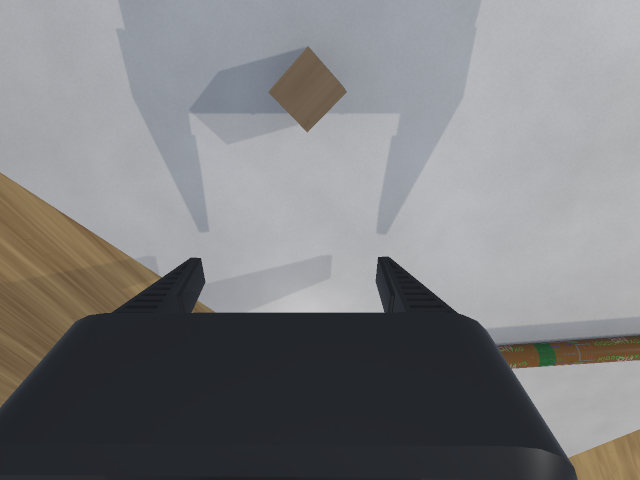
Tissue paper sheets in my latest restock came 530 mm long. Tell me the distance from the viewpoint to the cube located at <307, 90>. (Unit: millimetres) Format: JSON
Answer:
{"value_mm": 115}
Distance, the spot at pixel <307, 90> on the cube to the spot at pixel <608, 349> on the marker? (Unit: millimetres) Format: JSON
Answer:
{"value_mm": 205}
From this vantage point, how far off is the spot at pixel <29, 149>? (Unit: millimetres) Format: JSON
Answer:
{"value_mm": 141}
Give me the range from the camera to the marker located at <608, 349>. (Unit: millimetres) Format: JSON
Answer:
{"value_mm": 190}
